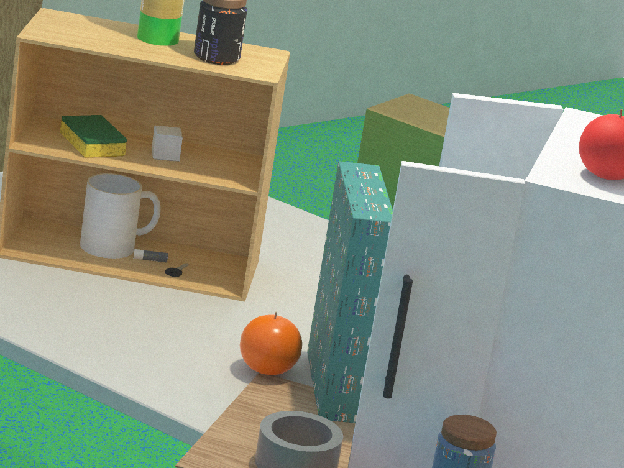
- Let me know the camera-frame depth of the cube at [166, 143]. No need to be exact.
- 302 centimetres
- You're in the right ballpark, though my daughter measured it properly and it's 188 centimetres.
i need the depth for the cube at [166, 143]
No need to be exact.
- 188 centimetres
